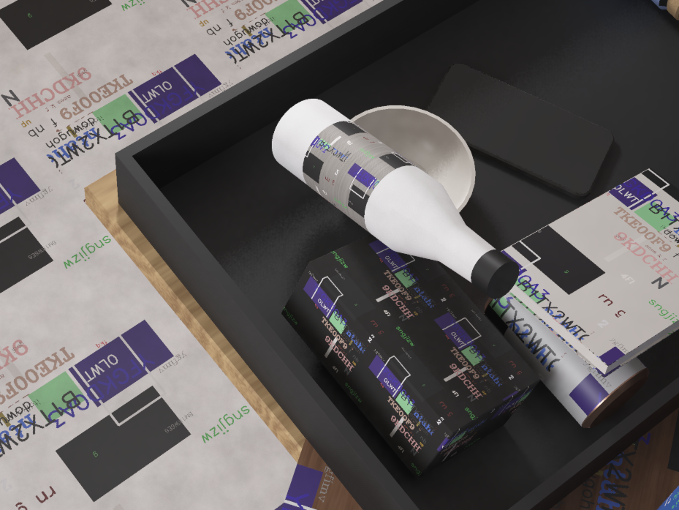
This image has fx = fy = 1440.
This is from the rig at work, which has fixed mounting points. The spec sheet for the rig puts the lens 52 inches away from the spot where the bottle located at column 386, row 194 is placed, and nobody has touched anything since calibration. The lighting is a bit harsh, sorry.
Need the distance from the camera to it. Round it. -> 52 inches
